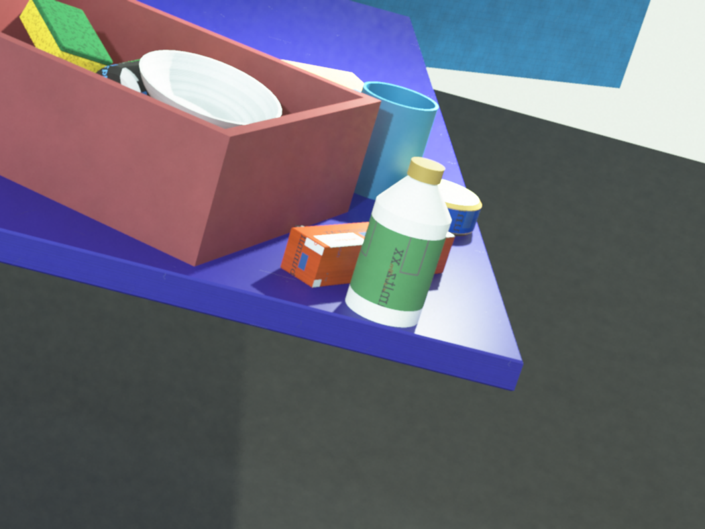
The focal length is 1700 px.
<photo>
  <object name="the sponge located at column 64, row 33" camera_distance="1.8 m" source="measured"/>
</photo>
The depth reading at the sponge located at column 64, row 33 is 1.8 m.
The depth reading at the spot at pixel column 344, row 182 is 1.89 m.
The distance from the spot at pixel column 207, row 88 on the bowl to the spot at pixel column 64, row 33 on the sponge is 0.16 m.
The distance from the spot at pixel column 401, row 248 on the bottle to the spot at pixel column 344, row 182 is 0.29 m.
